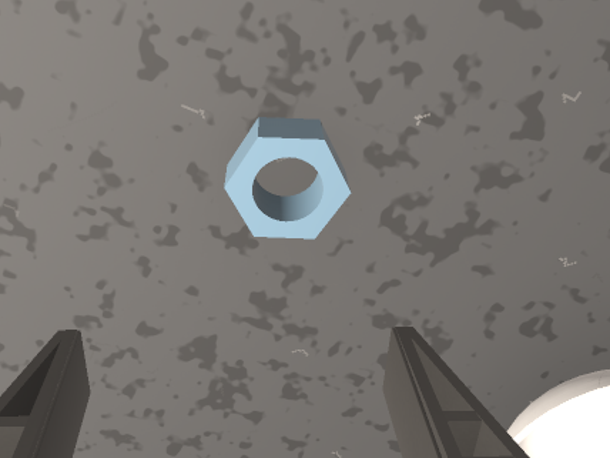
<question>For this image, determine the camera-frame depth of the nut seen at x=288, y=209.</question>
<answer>About 193mm from the camera.</answer>
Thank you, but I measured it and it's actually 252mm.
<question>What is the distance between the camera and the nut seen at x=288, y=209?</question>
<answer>Using the given value, 252mm.</answer>
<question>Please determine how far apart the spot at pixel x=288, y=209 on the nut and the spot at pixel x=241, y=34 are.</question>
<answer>It comes to 70mm.</answer>
